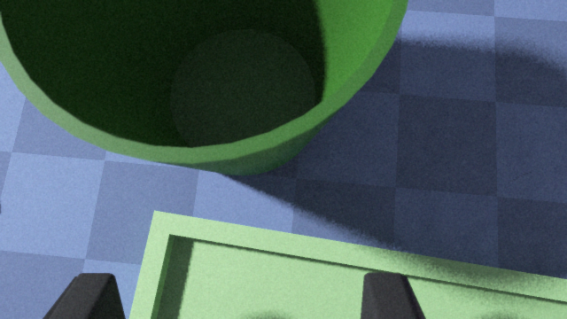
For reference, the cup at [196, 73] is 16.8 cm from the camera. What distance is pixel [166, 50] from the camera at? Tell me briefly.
Depth: 15.8 cm.
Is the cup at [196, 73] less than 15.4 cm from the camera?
Nope.
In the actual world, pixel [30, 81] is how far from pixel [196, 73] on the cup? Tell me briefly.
8.9 cm
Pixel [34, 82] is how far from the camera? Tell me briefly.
8.3 cm.
